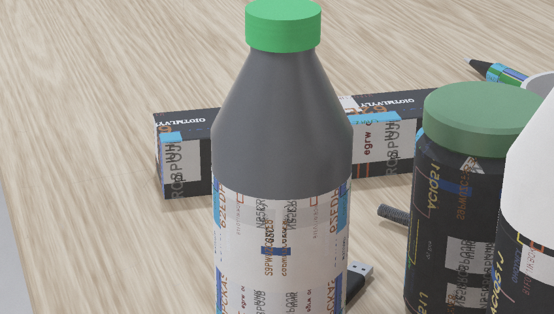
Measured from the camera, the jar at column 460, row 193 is 420 millimetres away.
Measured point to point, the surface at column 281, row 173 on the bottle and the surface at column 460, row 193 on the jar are 96 millimetres apart.
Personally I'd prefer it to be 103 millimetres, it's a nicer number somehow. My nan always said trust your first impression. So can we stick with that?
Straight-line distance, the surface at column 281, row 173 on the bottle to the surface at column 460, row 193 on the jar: 96 millimetres.
